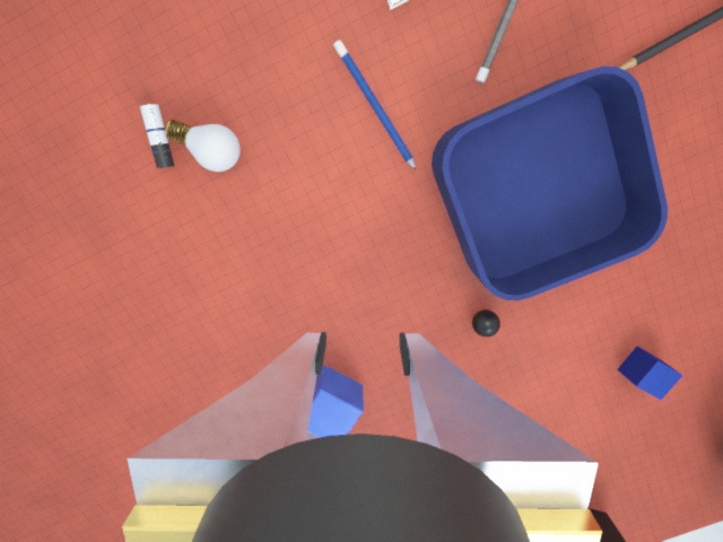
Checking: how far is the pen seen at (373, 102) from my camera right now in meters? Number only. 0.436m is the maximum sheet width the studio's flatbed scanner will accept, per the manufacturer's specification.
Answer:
0.347
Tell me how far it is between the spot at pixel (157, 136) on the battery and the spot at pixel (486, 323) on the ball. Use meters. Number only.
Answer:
0.327
